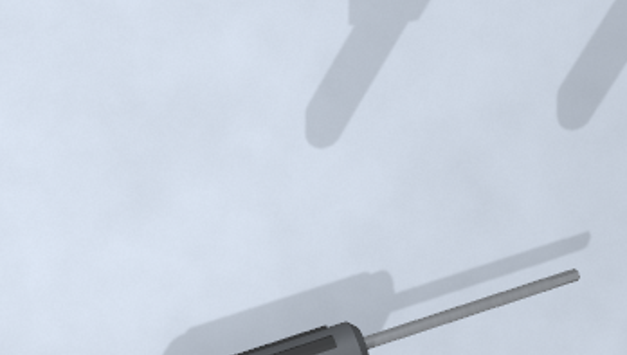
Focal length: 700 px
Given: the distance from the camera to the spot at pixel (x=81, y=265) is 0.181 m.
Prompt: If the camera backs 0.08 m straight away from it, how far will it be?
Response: 0.261 m

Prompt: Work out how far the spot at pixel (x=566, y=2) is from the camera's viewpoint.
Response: 0.209 m

